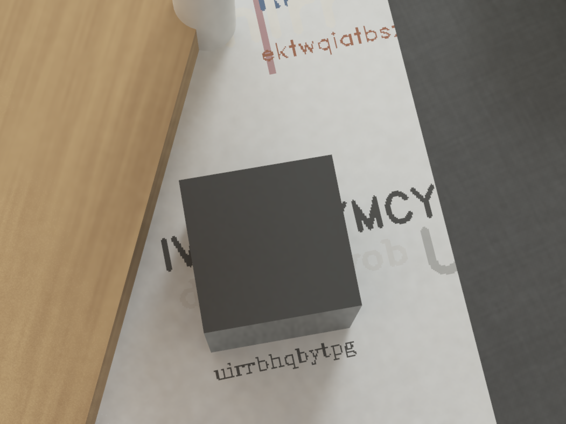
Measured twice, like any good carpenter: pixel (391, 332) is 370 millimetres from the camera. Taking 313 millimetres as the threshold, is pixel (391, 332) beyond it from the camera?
yes
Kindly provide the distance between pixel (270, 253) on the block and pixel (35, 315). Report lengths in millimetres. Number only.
82
